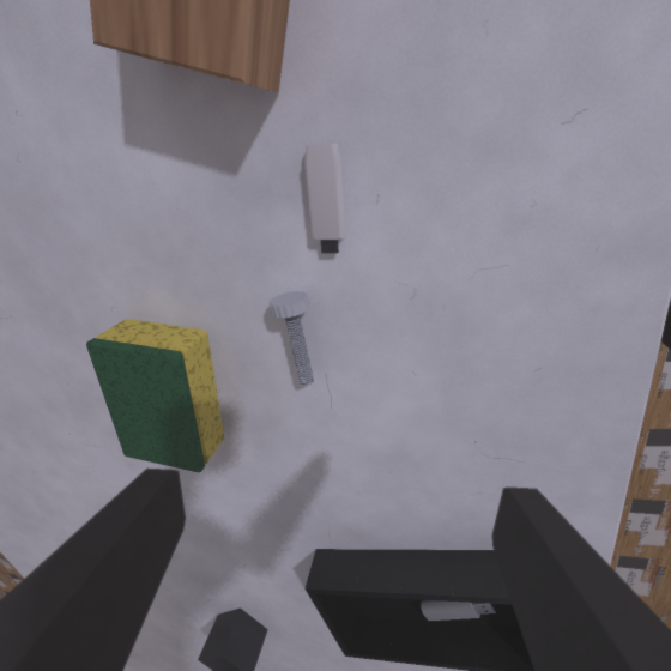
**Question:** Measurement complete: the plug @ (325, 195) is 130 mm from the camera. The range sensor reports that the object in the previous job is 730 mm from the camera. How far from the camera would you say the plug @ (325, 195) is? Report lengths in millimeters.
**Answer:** 130 mm

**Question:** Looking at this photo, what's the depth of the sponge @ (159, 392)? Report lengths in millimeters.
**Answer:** 167 mm

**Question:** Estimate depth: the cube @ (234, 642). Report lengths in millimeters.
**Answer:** 288 mm

